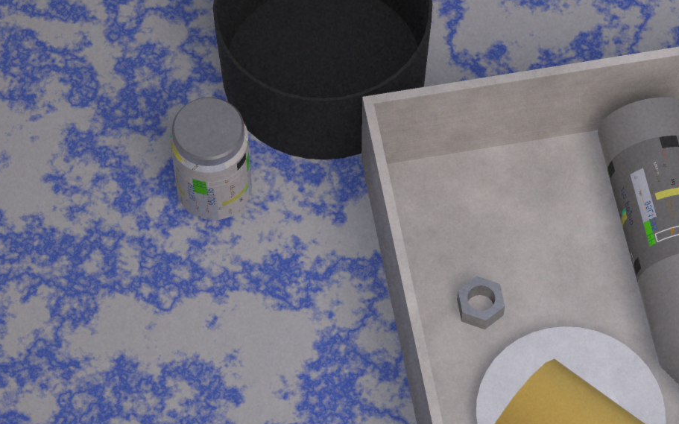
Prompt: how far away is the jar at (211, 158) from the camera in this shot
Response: It's about 1.98 meters away.

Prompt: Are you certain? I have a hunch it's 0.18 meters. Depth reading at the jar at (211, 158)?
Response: 1.98 meters from the camera.

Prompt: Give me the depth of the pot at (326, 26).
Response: Looks like 2.17 meters.

